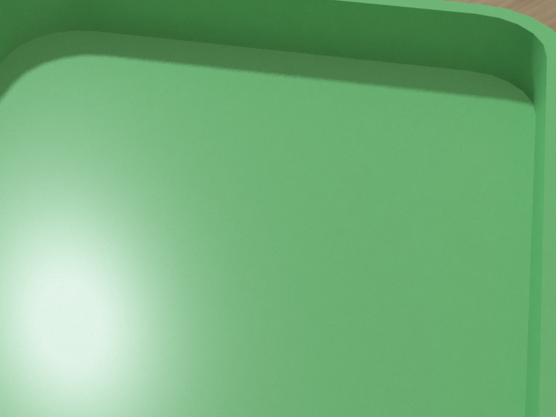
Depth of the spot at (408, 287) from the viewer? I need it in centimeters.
approx. 27.2 cm

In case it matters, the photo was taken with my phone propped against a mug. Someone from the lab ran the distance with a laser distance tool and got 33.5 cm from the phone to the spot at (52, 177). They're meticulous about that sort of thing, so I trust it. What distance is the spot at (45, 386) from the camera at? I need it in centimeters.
approx. 26.3 cm

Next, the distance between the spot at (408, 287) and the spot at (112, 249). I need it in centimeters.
approx. 9.5 cm

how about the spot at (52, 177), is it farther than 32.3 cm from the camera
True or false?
true

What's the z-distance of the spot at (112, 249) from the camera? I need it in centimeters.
approx. 30.5 cm

